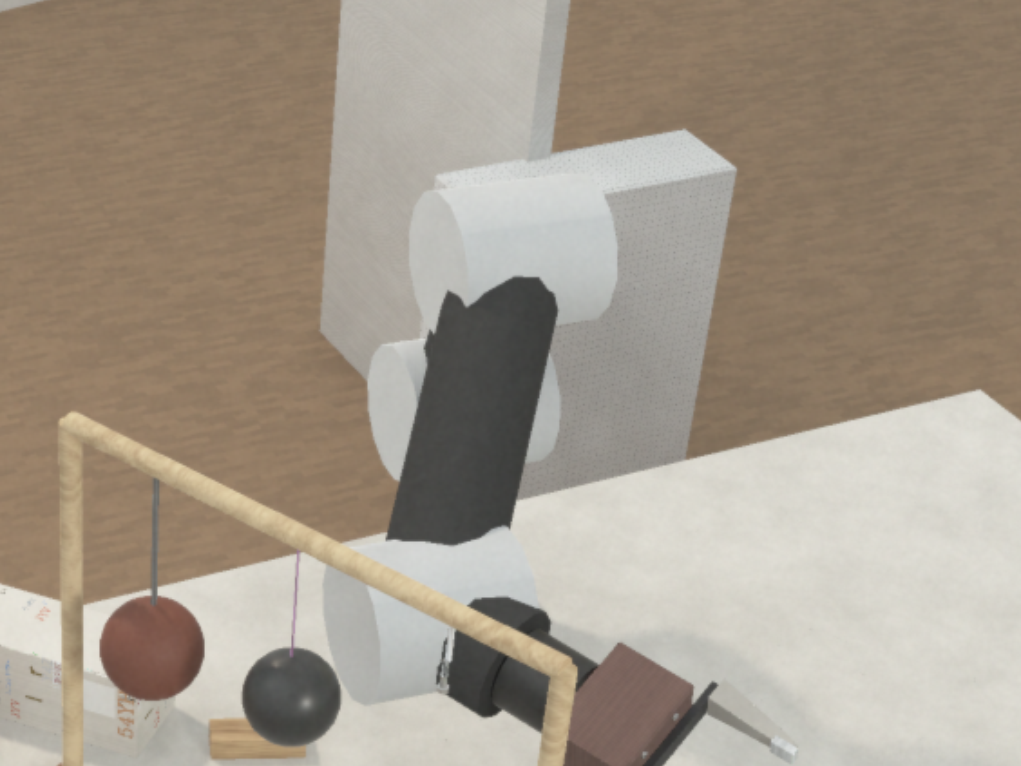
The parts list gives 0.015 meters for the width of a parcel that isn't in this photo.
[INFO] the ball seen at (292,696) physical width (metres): 0.06
